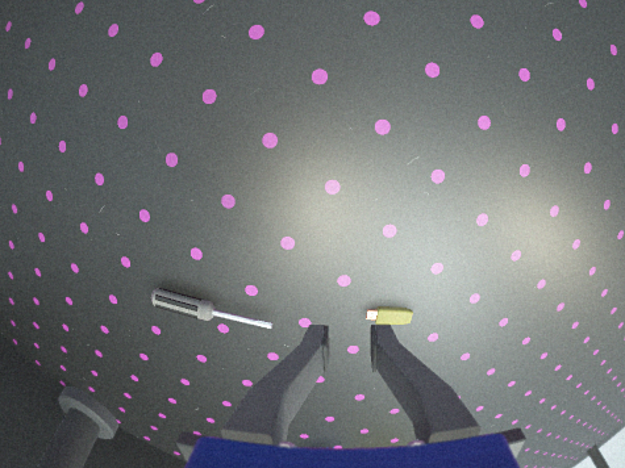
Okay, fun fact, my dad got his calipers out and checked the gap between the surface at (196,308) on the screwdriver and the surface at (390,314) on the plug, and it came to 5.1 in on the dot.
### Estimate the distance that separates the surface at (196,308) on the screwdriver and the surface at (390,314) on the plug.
5.1 in

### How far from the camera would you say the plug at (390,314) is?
approximately 7.8 in

